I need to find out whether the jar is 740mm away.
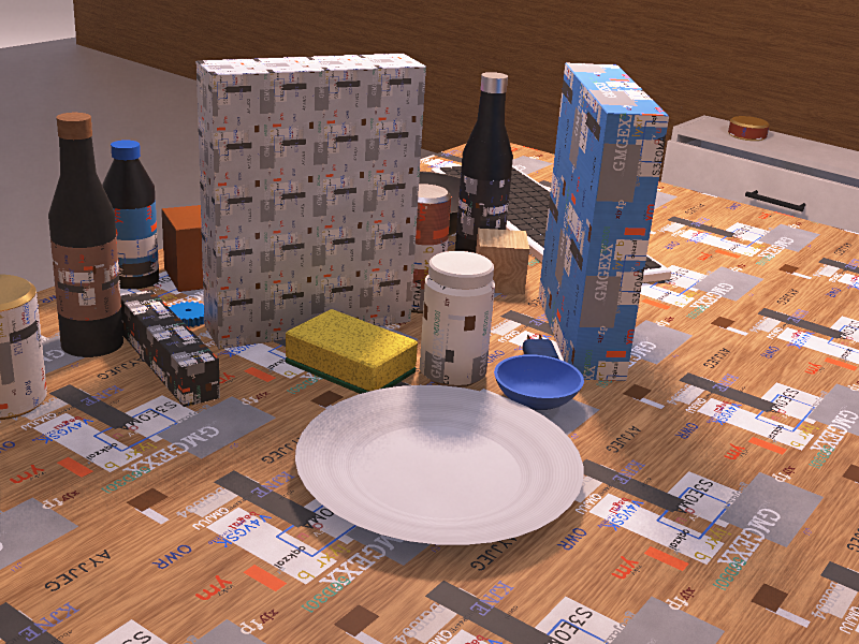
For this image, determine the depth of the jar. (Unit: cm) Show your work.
Real span ~ 12.8 cm
Endpoints: (450, 385), (463, 251)
Apparent span = sqrt((463 - 450)**2 + (385 - 251)**2) = 135 px
Focal length ~ 1090 px
Distance = focal length * real span / apparent span = 1090 * 12.8 / 135 = 103.3 cm
